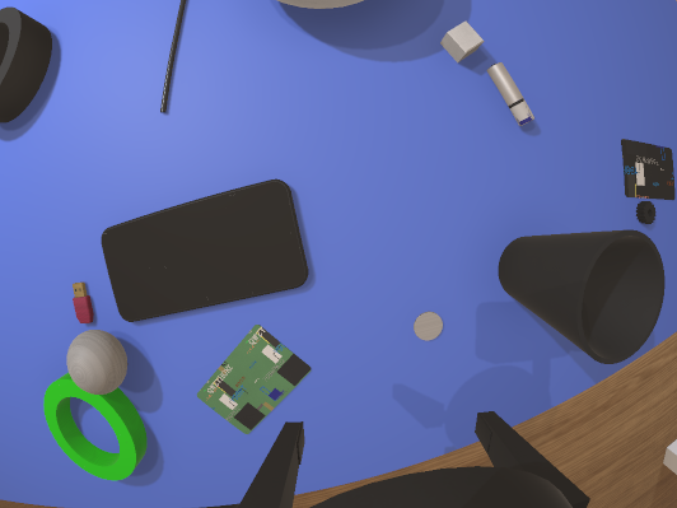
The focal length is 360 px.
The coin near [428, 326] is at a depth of 253 mm.
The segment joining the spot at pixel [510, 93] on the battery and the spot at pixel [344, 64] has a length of 125 mm.
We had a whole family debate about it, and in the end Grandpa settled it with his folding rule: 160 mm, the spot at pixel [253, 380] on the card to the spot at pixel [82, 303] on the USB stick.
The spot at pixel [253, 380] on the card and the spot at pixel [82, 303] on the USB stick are 160 mm apart.
